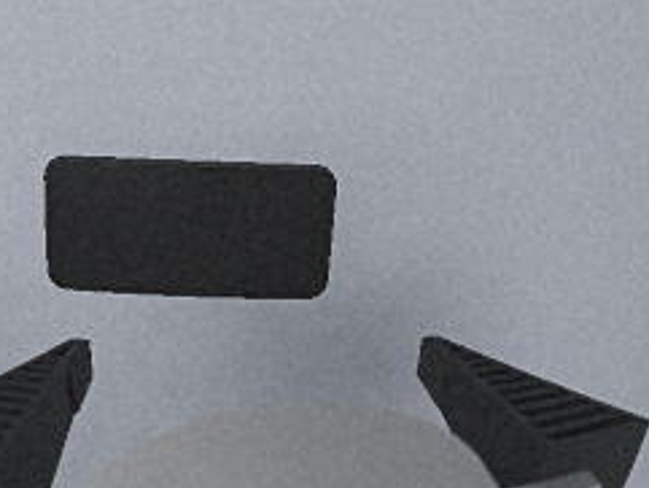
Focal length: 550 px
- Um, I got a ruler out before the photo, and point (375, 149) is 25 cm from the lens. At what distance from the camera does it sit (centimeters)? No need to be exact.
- It's 25 cm.
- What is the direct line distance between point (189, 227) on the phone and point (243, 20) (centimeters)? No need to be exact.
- 9 cm
